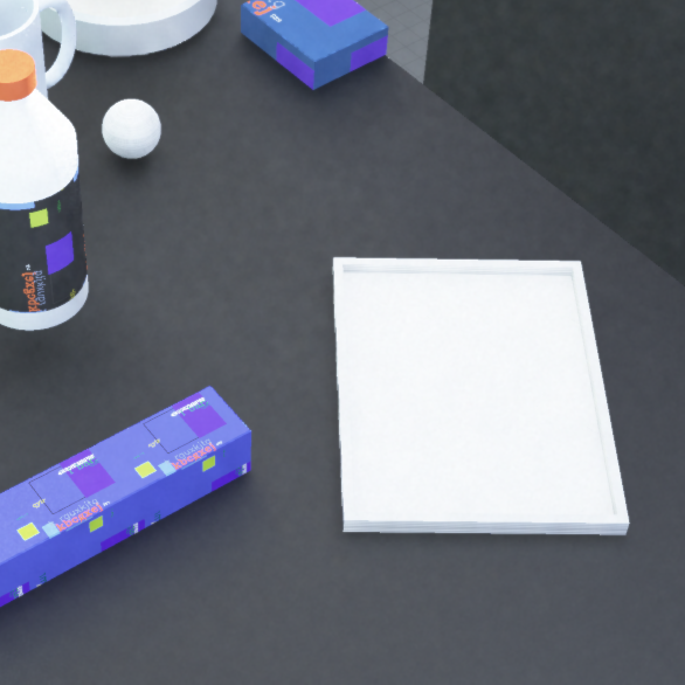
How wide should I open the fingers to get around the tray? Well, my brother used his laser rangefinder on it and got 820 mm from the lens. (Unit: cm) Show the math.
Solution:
Distance from the camera ≈ 82.0 cm (from the question)
Opposite edges: (338, 395), (604, 395)
Span in the image = 604 - 338 = 266 px
Focal length ≈ 1650 px
Physical span = distance from the camera × span in the image / focal length = 82.0 × 266 / 1650 = 13.2 cm
